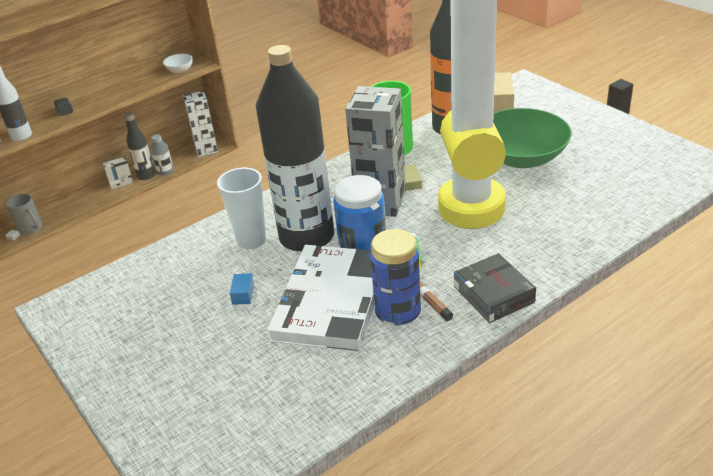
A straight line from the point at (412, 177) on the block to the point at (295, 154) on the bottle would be 0.28m long.
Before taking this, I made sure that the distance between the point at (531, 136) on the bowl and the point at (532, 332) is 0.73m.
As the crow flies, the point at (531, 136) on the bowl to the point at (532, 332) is 0.73m.
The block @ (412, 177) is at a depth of 1.36m.
